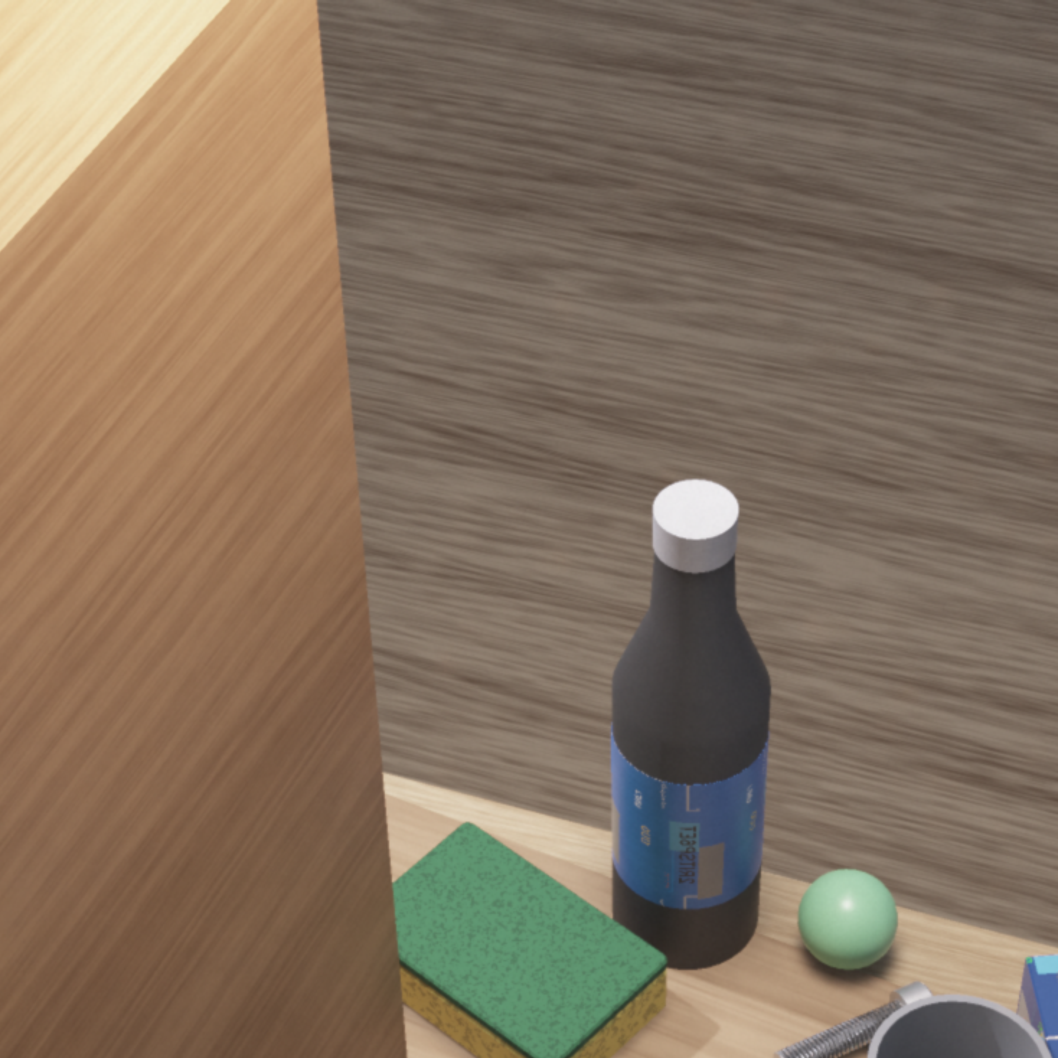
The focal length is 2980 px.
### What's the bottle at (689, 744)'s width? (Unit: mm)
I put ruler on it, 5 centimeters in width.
50 millimeters

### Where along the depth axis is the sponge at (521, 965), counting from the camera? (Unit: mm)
1001 millimeters

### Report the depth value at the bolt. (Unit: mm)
991 millimeters

